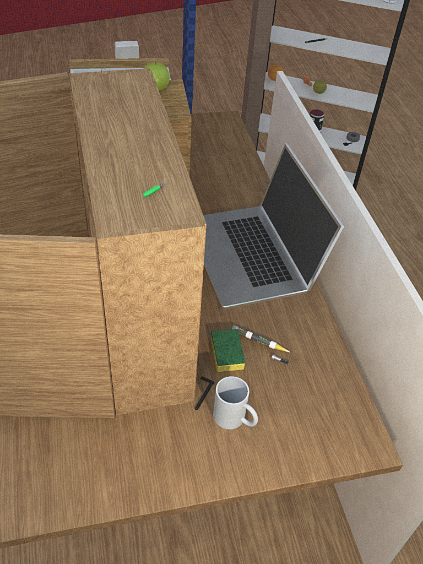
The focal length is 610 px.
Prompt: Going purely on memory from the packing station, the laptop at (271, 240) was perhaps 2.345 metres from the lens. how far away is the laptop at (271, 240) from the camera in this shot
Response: 1.705 metres

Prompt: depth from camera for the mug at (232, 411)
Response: 1.249 metres

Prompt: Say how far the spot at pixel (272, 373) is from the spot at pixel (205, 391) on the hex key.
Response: 0.166 metres

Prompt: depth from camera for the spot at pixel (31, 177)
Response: 1.42 metres

